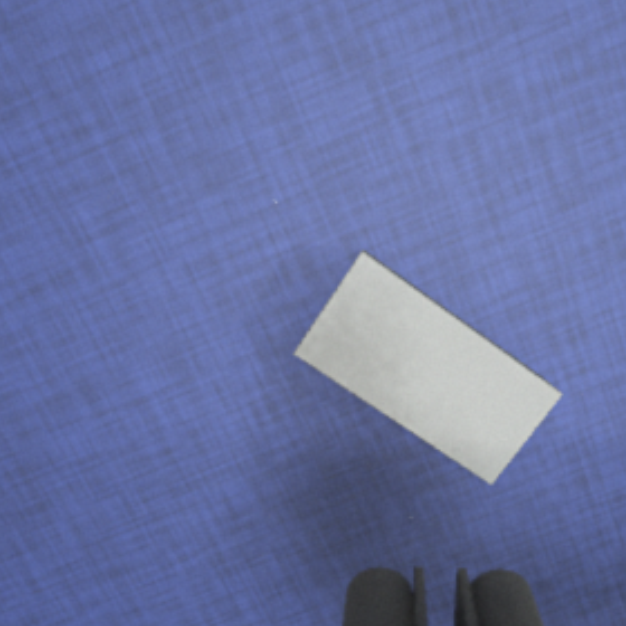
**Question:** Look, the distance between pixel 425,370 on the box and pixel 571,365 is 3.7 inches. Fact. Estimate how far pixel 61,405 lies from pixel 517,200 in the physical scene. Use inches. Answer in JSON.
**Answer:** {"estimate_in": 10.9}

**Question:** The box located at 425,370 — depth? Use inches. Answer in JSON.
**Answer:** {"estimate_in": 11.9}

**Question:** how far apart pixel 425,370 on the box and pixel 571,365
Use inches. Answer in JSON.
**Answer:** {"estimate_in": 3.7}

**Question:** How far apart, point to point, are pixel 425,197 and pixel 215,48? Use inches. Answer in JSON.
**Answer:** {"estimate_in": 5}

